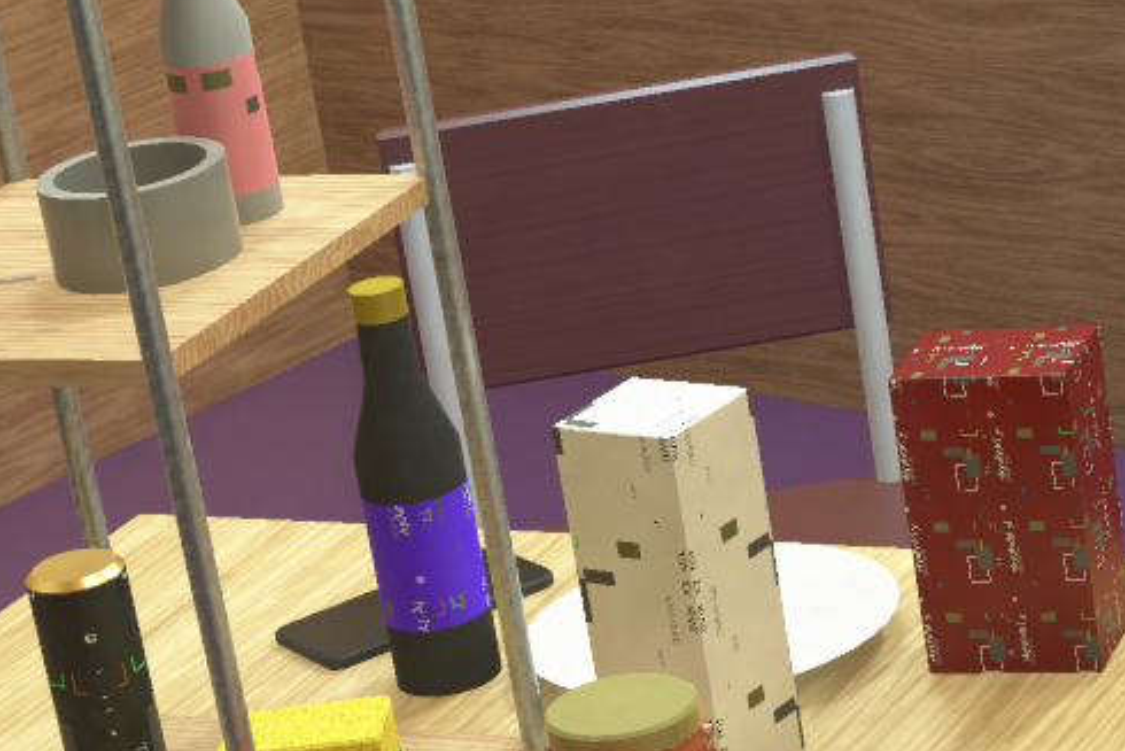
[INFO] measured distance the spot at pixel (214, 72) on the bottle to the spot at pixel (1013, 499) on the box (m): 0.47
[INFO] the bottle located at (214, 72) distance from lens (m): 2.1
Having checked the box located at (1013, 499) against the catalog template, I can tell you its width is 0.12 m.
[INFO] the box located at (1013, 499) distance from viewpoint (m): 2.43
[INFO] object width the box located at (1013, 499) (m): 0.12
